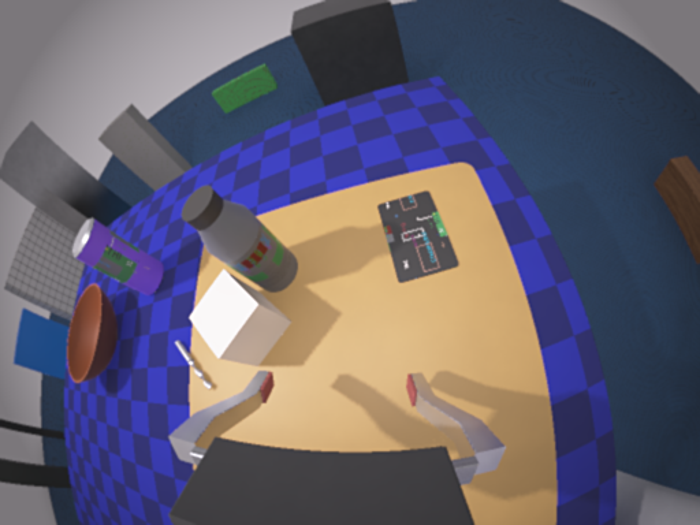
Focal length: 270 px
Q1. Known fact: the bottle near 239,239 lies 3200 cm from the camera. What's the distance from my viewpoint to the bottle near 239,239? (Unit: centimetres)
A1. That 3200 cm doesn't fit this picture. I'd estimate 18.5 cm.

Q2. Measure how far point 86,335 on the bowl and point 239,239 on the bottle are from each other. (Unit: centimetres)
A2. around 43.1 cm

